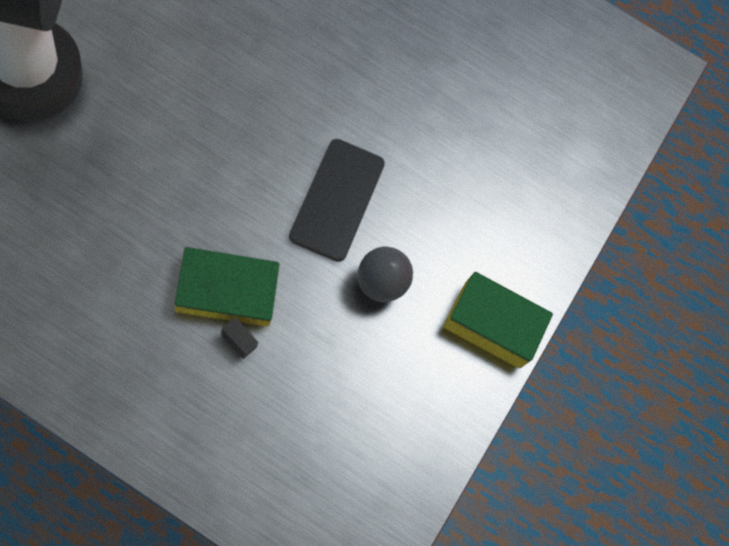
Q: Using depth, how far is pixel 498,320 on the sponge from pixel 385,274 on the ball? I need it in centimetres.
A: 14.9 cm.
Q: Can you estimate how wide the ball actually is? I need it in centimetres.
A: 6.4 cm.
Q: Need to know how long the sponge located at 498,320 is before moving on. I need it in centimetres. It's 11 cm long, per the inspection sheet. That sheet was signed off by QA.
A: 11 cm.
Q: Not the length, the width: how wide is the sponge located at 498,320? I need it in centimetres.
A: 7.8 cm.
